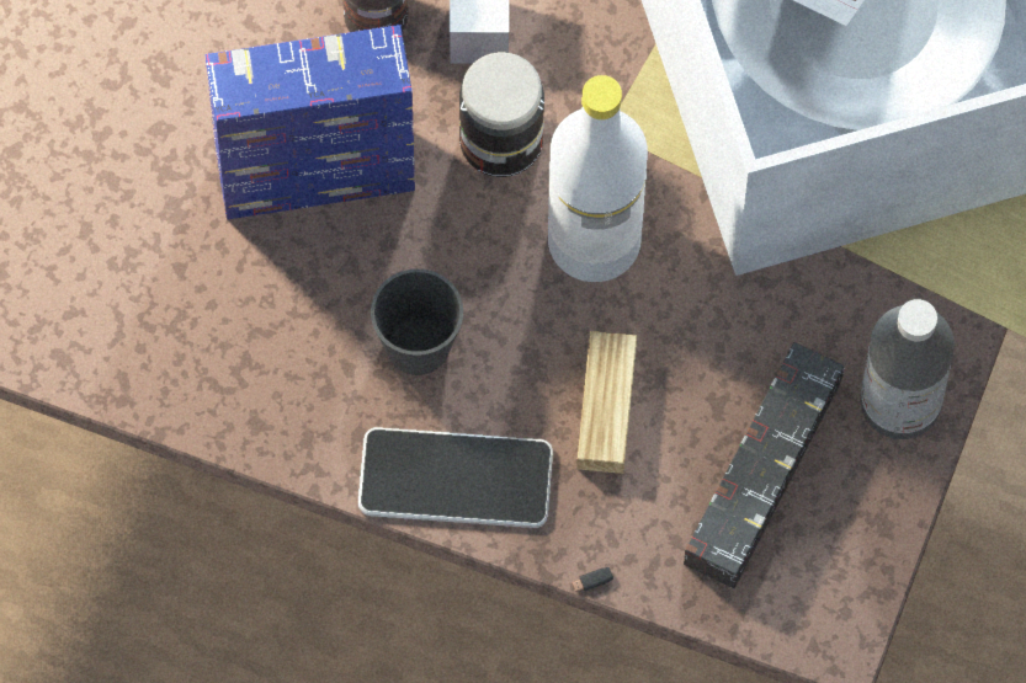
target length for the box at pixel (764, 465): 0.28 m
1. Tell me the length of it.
around 0.2 m
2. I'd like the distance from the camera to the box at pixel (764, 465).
around 4.49 m
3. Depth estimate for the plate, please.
around 4.57 m
